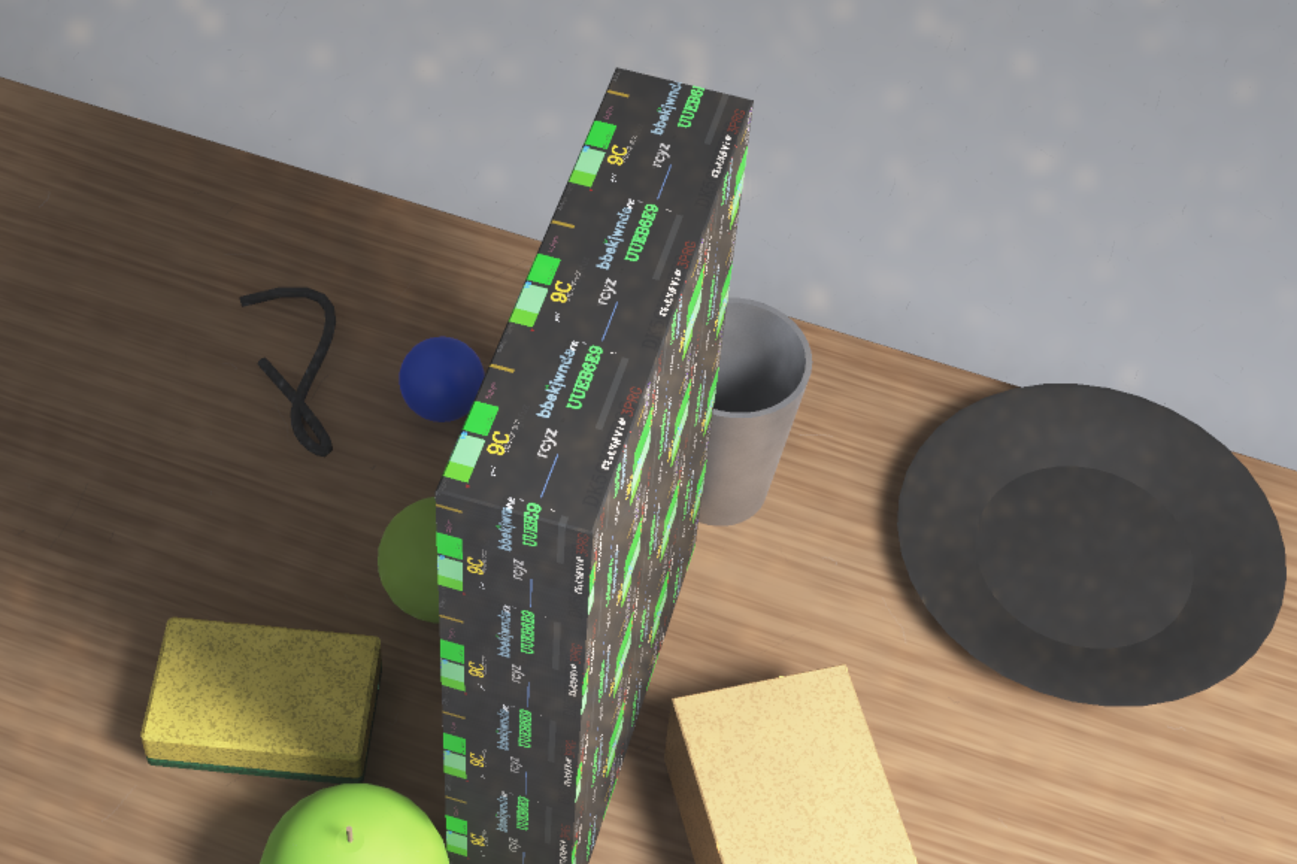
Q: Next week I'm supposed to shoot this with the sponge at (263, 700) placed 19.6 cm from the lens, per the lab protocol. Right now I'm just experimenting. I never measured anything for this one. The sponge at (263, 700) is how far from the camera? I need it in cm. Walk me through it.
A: Actual size ~ 10.1 cm
Edge pixels: (151, 690), (374, 711)
Size in pixels = sqrt((374 - 151)**2 + (711 - 690)**2) = 224 px
Focal length ~ 2270 px
Distance = focal length * actual size / size in pixels = 2270 * 10.1 / 224 = 102.4 cm
